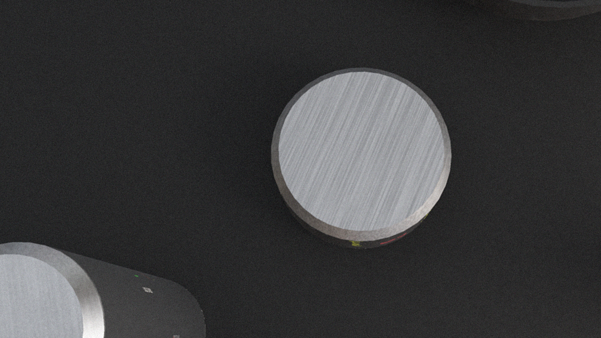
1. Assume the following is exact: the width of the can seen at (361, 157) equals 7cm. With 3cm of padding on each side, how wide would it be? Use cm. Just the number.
13
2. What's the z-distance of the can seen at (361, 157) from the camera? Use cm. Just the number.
23
